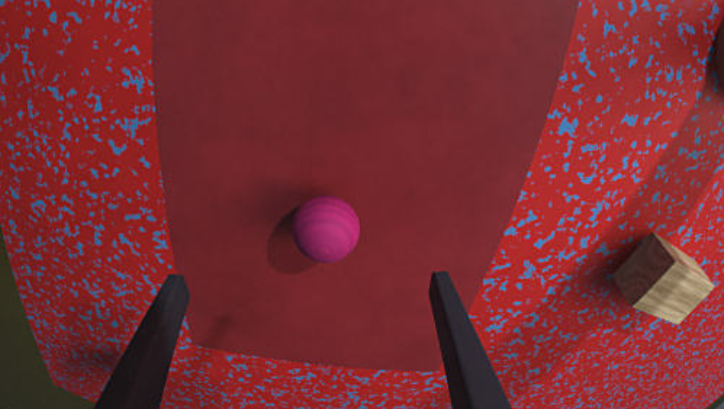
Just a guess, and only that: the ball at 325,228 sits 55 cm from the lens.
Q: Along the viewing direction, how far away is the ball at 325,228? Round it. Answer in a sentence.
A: In camera coordinates, the ball at 325,228 has a depth of 22 cm.
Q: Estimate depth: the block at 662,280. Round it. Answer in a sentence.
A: Seen from the camera, the block at 662,280 lies at a depth of 26 cm.
